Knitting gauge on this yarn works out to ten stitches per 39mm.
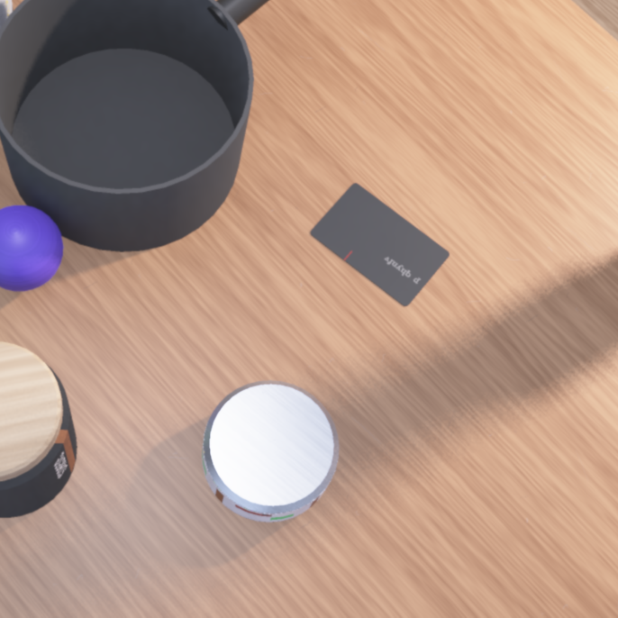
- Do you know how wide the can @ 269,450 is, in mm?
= 83
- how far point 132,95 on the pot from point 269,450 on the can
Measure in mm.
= 286
